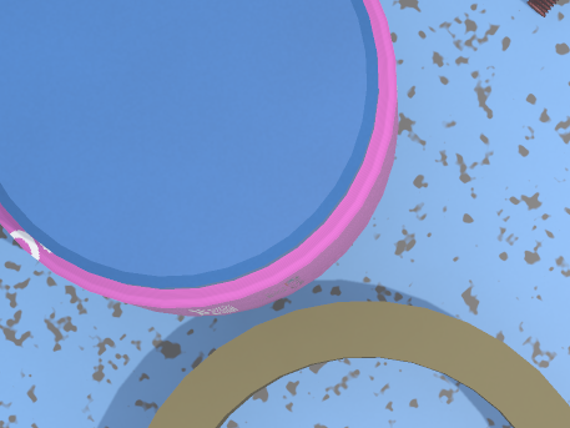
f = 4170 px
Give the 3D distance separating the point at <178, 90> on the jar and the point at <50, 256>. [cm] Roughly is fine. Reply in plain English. About 4 centimeters apart.
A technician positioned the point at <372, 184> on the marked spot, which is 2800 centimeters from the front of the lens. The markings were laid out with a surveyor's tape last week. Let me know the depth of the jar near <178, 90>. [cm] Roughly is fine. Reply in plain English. 73 centimeters from the camera.
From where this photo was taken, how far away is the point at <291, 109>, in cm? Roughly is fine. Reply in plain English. About 73 centimeters.
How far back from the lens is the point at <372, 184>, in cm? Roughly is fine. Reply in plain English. It looks closer to 74 centimeters, so I'd double-check that 2800 centimeters.
